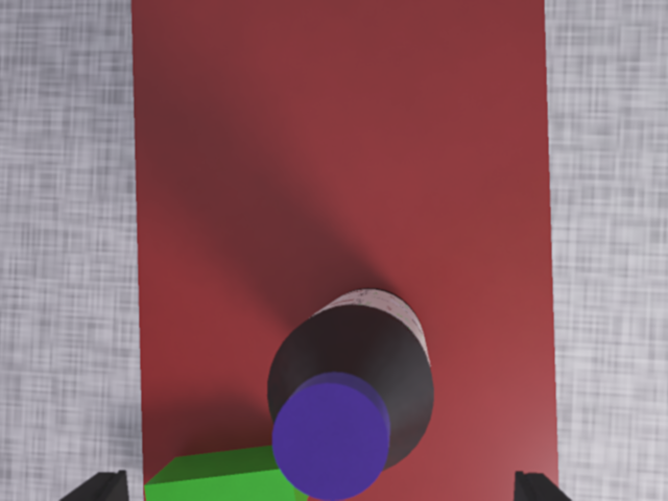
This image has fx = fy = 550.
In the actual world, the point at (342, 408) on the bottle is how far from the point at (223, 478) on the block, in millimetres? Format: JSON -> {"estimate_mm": 161}
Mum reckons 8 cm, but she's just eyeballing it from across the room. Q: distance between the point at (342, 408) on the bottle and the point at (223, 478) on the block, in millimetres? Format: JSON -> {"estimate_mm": 161}
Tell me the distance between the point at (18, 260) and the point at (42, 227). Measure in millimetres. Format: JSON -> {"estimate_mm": 24}
